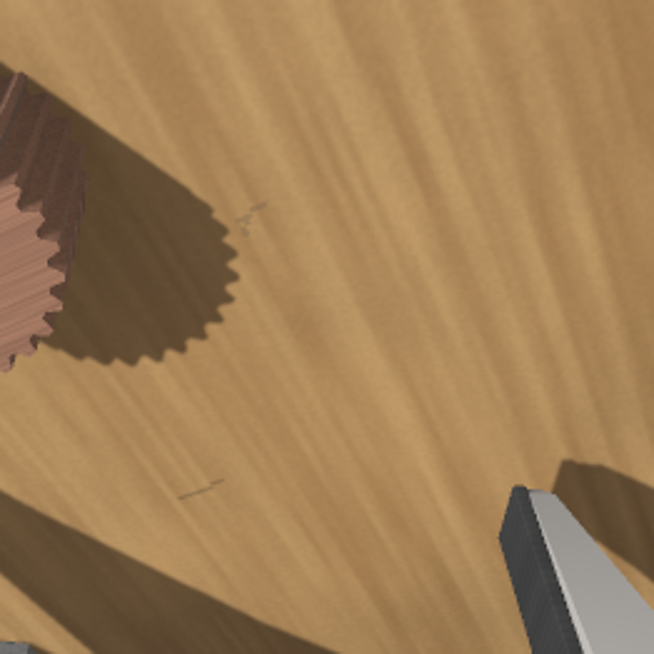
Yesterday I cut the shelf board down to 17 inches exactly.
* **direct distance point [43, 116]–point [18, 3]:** 0.4 inches
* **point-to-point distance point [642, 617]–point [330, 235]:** 1.9 inches
